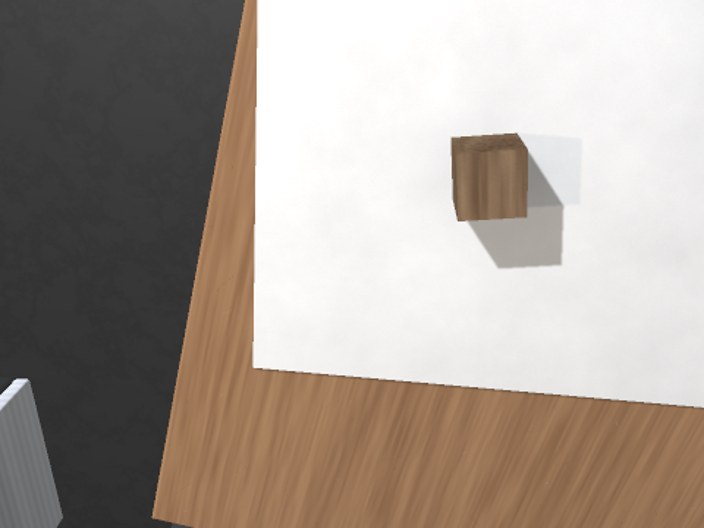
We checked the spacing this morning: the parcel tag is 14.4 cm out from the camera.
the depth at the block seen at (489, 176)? Around 35.9 cm.
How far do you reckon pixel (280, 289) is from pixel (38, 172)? Around 88.5 cm.
